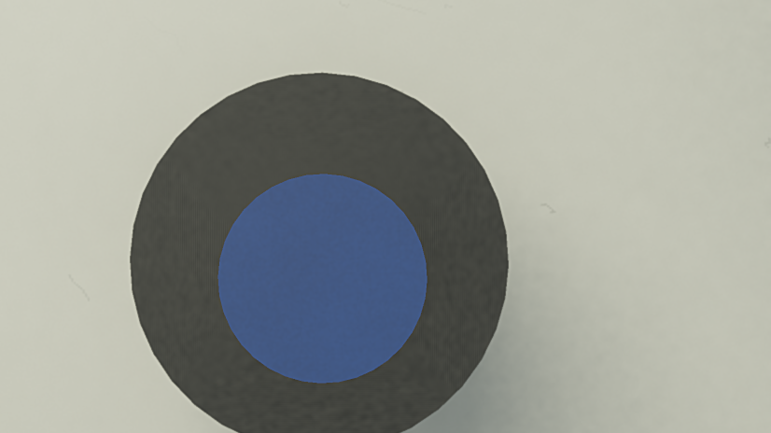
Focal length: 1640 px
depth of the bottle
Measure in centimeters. 23.5 cm
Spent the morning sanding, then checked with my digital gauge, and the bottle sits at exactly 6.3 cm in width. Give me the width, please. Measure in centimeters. 6.3 cm
